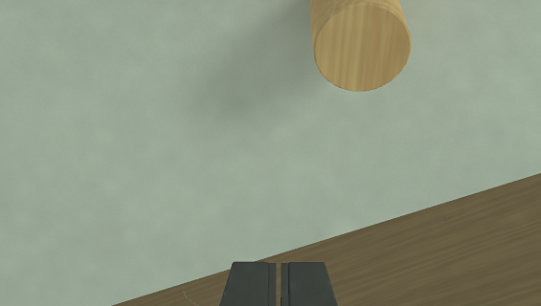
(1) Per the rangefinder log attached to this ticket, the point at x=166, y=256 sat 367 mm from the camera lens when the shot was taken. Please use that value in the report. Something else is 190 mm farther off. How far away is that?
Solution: Going by the figure you gave, it's 557 mm.
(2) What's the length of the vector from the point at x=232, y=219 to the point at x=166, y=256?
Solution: It comes to 41 mm.
